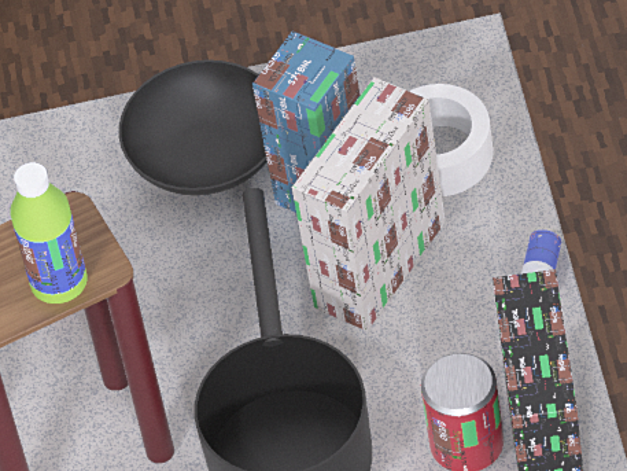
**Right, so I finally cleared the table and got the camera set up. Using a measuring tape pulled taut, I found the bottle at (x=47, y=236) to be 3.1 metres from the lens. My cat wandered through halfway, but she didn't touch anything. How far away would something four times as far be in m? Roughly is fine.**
12.4 metres

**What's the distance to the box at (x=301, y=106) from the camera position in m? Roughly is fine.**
3.4 metres

